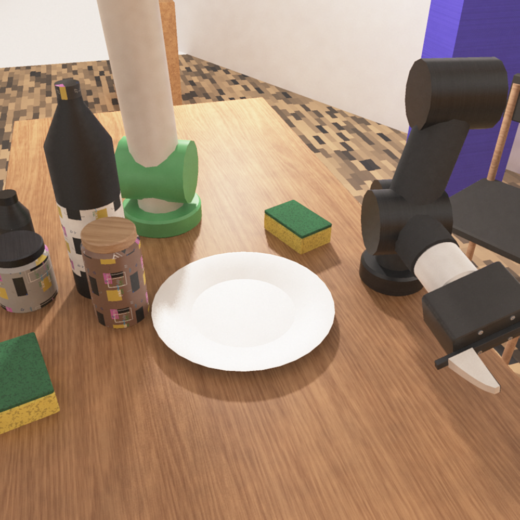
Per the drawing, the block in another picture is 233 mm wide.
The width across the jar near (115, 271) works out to 75 mm.
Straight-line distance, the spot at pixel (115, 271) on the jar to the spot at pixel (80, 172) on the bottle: 134 mm.
